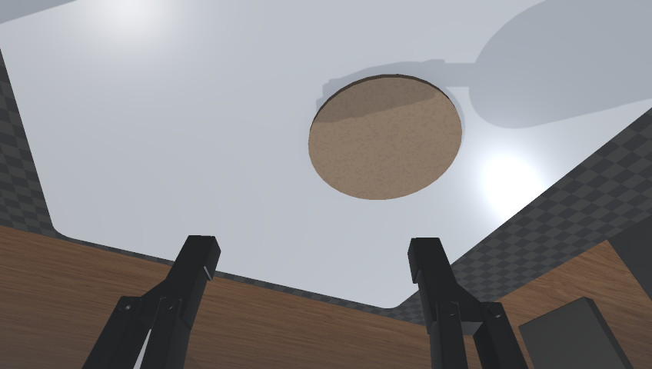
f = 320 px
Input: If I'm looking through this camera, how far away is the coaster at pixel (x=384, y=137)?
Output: 19 centimetres
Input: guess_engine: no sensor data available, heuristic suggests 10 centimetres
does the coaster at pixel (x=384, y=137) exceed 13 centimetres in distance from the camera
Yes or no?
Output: yes
